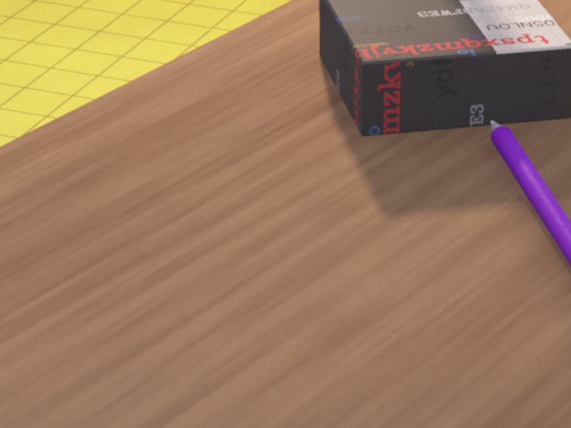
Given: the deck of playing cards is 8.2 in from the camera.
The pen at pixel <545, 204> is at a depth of 25.5 in.
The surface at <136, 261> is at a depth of 24.8 in.
